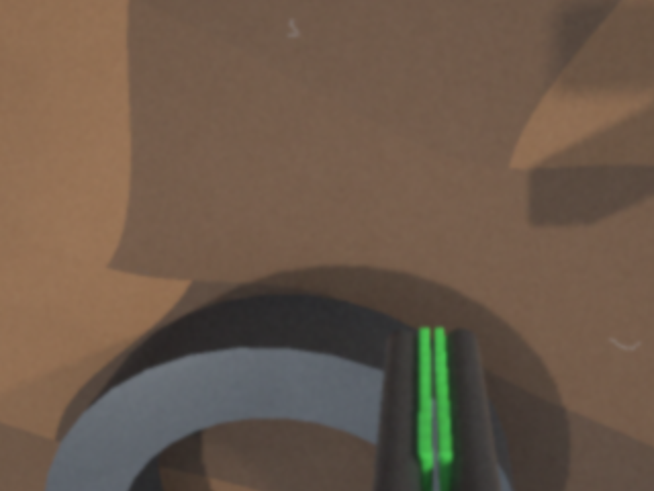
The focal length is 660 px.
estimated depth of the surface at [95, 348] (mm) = 168
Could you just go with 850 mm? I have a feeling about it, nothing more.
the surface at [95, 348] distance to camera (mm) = 168
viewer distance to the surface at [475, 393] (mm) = 85
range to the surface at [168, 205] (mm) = 151
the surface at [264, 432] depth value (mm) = 171
